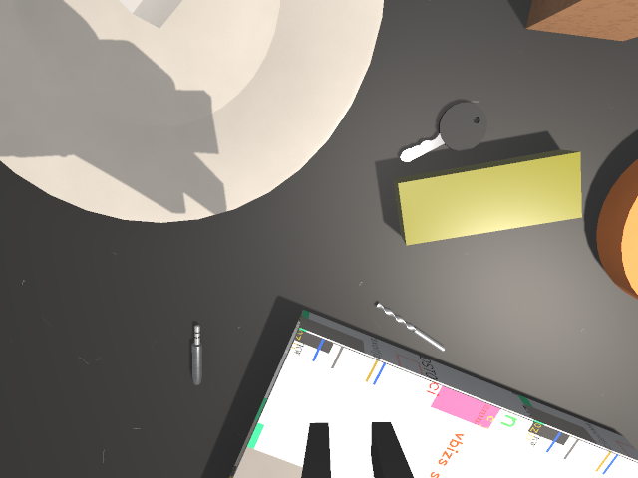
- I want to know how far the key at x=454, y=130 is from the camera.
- Approximately 0.247 metres
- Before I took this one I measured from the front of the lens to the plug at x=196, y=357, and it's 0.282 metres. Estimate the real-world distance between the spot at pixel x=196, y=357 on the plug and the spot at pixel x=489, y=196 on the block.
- Approximately 0.208 metres
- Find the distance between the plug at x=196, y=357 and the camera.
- 0.282 metres
